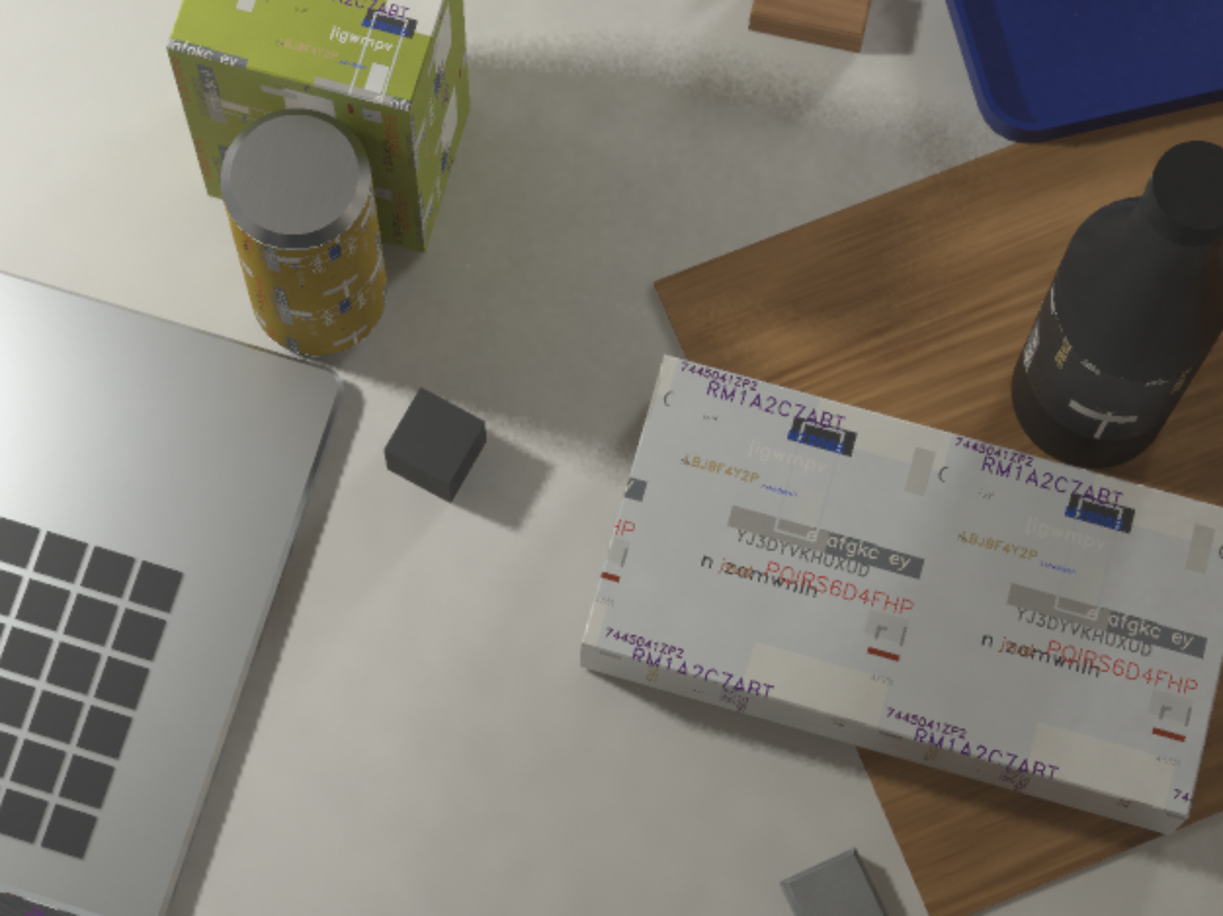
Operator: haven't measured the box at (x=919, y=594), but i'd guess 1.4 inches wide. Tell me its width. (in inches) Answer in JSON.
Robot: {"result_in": 4.7}
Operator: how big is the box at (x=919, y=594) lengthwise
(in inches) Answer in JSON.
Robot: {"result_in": 8.7}
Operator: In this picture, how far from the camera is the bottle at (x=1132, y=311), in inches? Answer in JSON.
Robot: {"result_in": 44}
